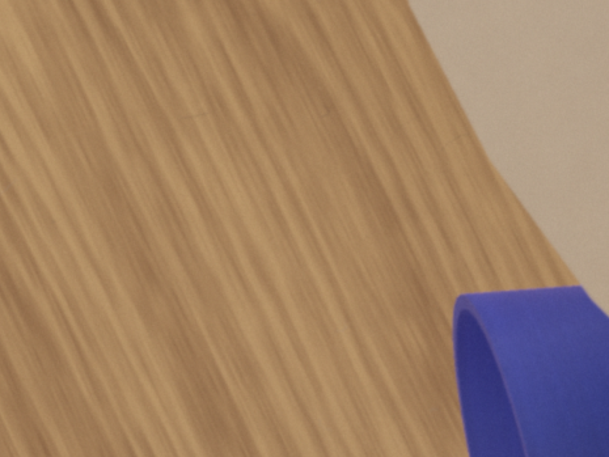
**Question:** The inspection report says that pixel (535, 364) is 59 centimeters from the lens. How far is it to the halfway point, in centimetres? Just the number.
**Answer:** 29.5

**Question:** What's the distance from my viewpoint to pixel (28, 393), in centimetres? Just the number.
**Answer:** 73

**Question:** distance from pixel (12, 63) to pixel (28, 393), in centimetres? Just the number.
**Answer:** 8.4

